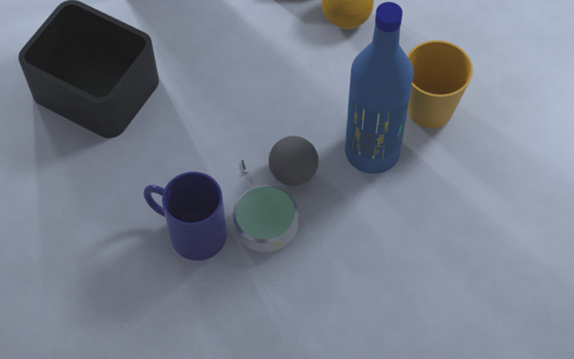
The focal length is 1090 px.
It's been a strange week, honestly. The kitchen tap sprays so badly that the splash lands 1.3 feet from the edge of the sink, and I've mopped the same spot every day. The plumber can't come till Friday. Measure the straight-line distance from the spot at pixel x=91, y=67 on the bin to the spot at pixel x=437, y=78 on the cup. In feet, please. 1.6 feet.
